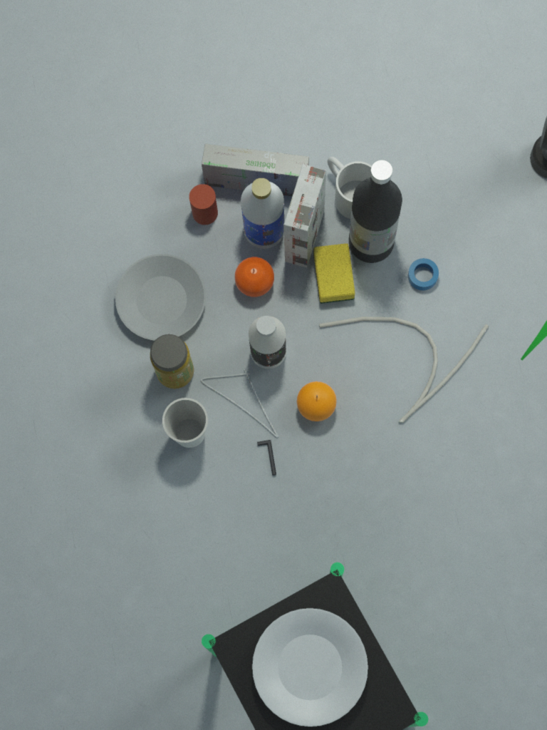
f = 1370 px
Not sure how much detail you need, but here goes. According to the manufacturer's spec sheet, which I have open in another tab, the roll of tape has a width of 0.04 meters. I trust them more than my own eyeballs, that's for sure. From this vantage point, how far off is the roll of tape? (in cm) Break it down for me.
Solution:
Real size: about 4.0 cm (from the question)
Endpoints: (408, 274), (438, 274)
Apparent size = 438 - 408 = 30 px
Distance = focal length * real size / apparent size = 1370 * 4.0 / 30 = 182.7 cm
